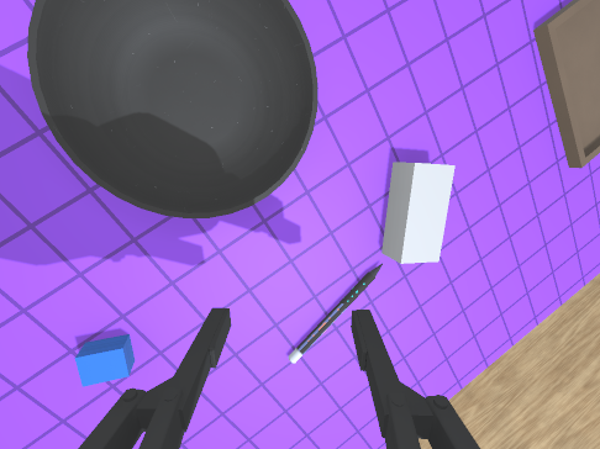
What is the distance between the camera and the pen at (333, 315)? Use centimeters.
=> about 23.3 centimeters
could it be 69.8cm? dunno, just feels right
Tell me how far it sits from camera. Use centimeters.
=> about 23.3 centimeters
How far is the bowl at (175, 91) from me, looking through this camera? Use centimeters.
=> about 16.9 centimeters
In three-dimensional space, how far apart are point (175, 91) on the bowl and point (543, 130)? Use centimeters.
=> about 31.5 centimeters
